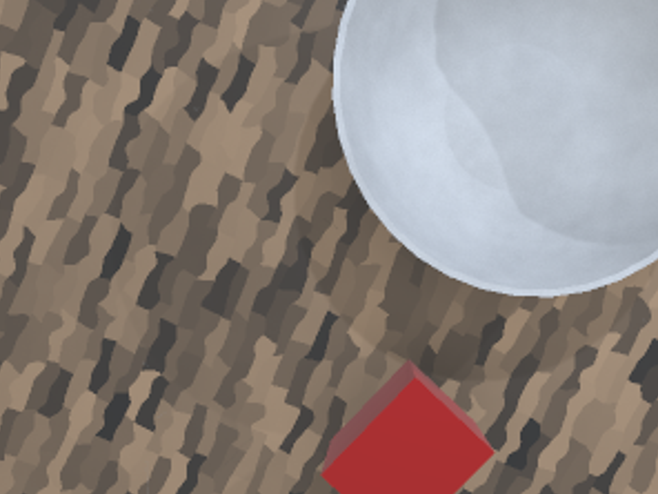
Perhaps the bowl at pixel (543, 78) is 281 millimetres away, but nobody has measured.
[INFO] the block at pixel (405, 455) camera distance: 267 millimetres
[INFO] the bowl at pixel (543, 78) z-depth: 327 millimetres
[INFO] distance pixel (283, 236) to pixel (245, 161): 41 millimetres
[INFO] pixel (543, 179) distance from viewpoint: 325 millimetres
